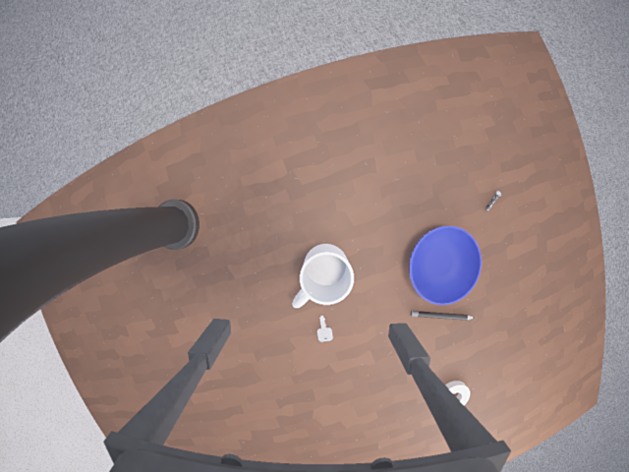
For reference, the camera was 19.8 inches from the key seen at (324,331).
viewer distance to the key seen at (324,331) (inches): 19.8
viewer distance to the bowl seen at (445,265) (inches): 19.2
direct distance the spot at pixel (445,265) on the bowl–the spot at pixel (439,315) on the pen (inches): 3.5
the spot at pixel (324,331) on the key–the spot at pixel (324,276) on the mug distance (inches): 3.8
